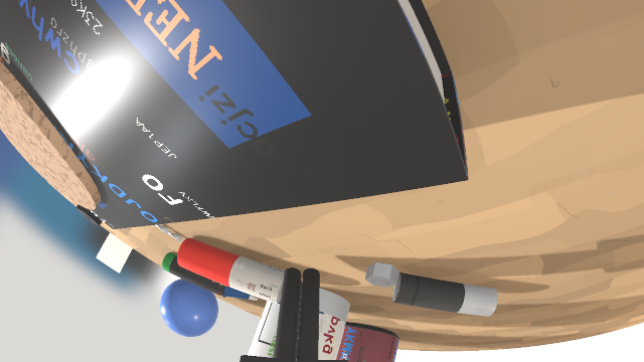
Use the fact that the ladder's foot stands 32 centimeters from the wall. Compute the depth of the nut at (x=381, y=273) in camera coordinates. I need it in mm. 115mm
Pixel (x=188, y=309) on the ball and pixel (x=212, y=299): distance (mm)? 36mm
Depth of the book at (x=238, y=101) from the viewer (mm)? 31mm
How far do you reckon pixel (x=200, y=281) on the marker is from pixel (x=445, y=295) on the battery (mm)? 201mm
